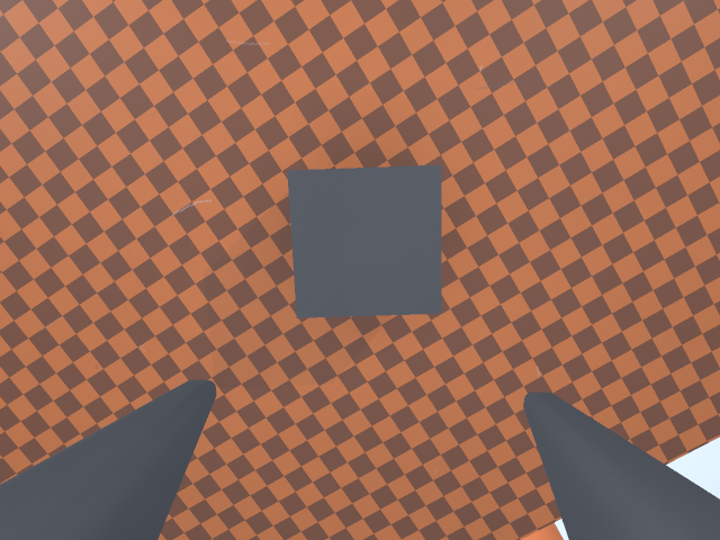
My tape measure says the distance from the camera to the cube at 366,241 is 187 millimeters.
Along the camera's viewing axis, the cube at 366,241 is 187 millimeters out.
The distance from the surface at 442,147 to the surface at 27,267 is 239 millimeters.
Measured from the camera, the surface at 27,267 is 254 millimeters away.
